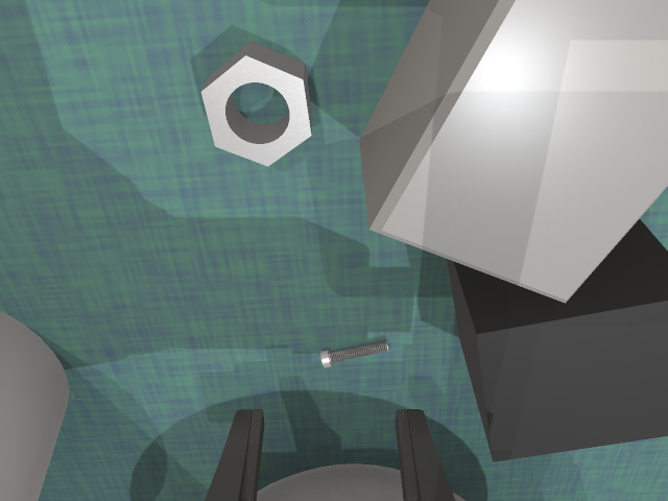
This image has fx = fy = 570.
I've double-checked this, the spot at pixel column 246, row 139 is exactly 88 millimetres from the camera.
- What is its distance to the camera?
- 88 millimetres
